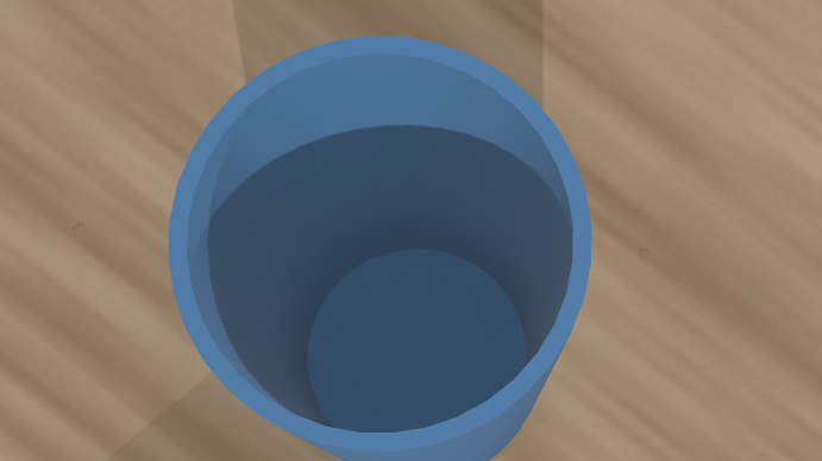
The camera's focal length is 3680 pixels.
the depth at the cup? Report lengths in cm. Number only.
70.2
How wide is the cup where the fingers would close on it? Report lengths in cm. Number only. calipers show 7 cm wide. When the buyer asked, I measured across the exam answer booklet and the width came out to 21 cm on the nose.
7
